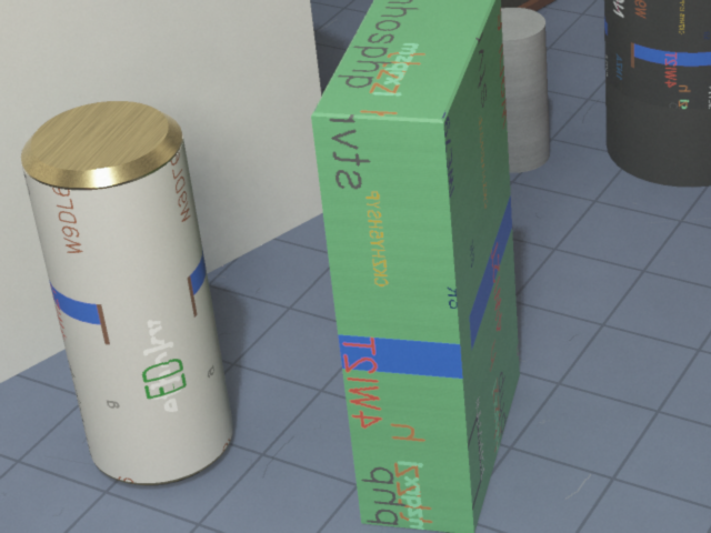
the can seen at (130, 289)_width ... 5 cm
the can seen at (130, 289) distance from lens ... 58 cm
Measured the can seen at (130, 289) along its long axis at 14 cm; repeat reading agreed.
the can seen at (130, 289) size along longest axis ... 14 cm
